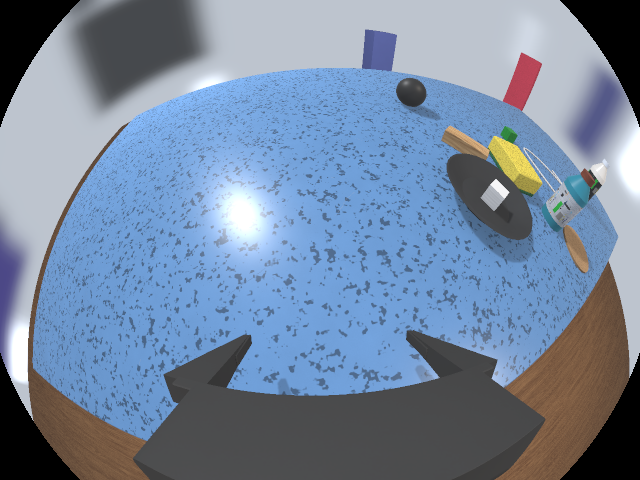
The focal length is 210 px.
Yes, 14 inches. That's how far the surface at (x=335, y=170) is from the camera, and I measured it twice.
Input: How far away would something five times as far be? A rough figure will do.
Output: 70 inches
